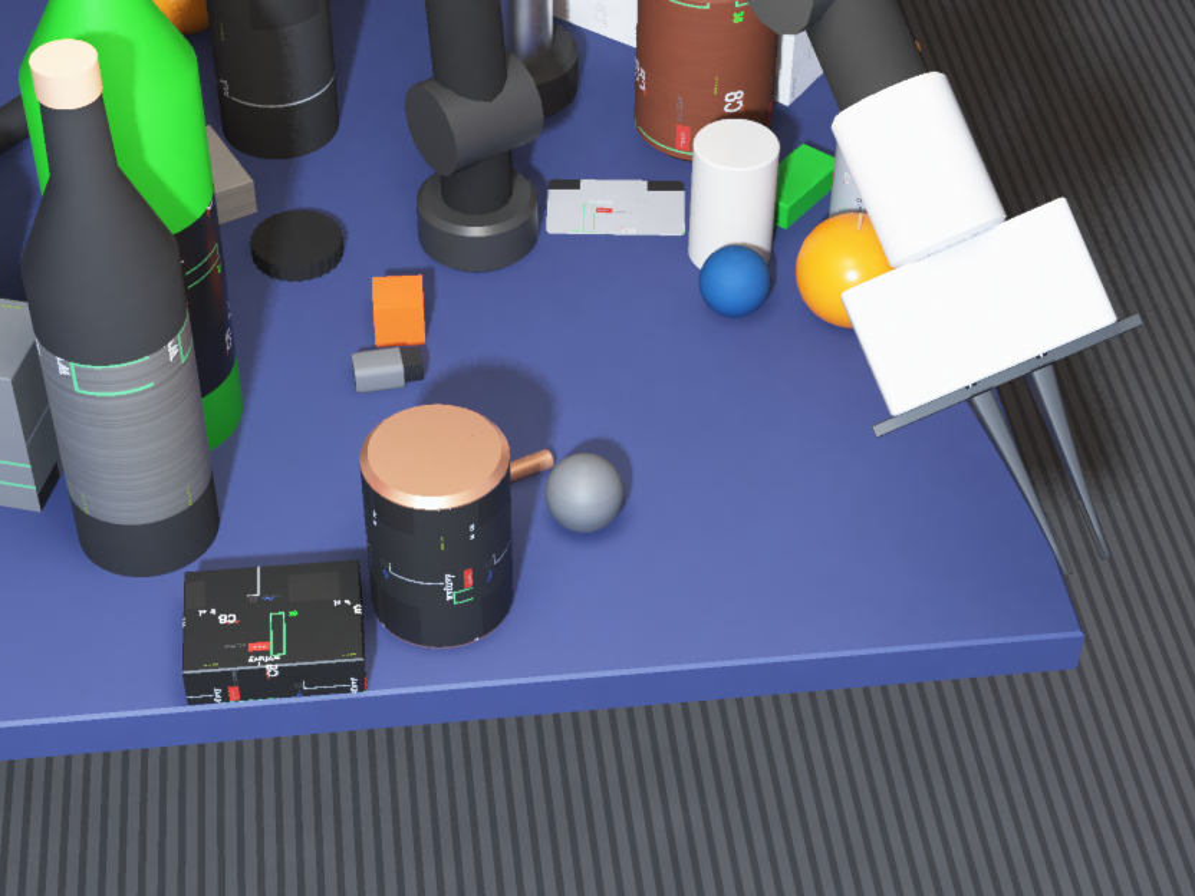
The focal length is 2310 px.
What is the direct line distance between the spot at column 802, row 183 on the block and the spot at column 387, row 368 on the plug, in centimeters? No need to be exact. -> 30
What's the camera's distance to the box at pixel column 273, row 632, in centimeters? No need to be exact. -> 116
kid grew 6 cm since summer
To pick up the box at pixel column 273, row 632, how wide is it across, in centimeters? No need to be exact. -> 9
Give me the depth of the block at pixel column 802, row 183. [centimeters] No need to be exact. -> 144
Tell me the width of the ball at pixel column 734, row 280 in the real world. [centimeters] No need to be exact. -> 4
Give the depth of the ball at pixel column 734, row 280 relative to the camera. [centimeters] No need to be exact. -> 135
